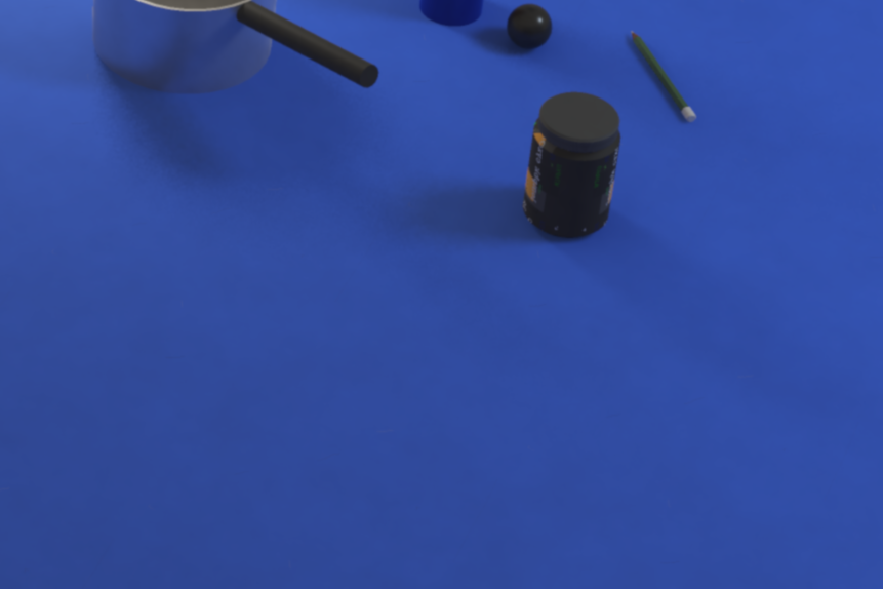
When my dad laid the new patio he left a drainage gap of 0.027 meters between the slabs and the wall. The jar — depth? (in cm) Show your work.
Real size ≈ 7.5 cm
Edges: (529, 158), (614, 171)
Apparent size = √((614 − 529)² + (171 − 158)²) = 86 px
Focal length ≈ 3890 px
Distance = focal length × real size / apparent size = 3890 × 7.5 / 86 = 339.2 cm
